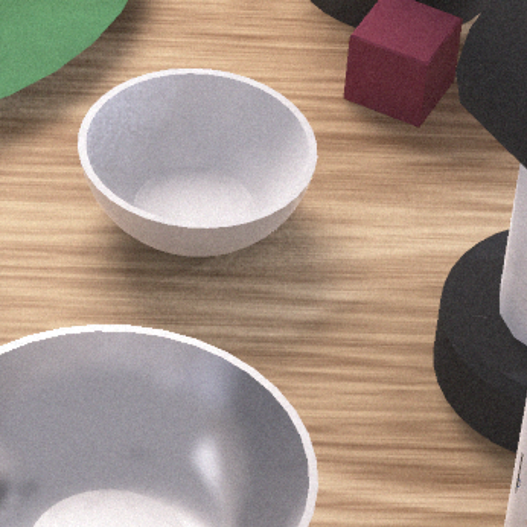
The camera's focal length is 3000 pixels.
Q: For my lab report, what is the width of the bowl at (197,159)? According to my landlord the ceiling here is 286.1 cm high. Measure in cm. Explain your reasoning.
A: Distance from the camera ≈ 113.4 cm
Endpoints: (81, 162), (316, 162)
Size in the image = 316 - 81 = 235 px
Physical size = distance from the camera * size in the image / focal length = 113.4 * 235 / 3000 = 8.9 cm
